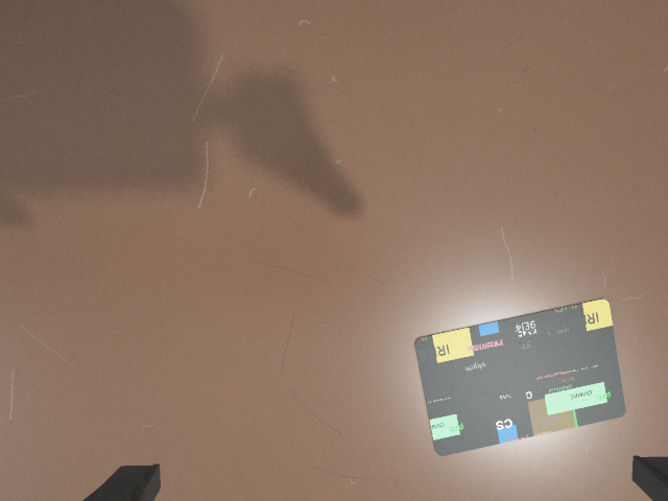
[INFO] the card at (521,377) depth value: 25.4 cm
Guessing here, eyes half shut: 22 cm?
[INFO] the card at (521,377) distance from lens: 25.4 cm
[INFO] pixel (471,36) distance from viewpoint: 24 cm
